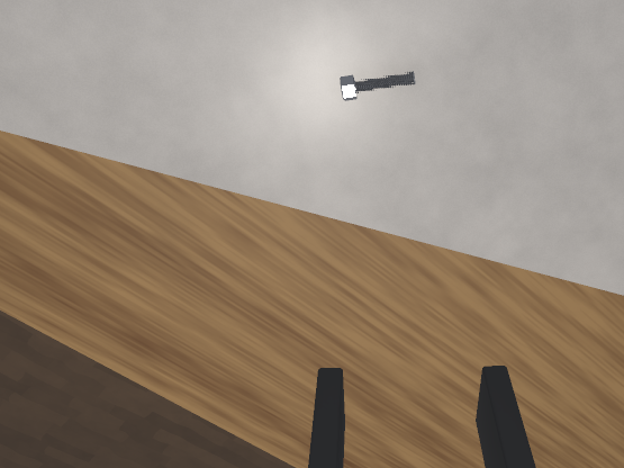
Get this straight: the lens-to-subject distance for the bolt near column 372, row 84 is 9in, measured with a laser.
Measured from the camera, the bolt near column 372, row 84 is 9in away.
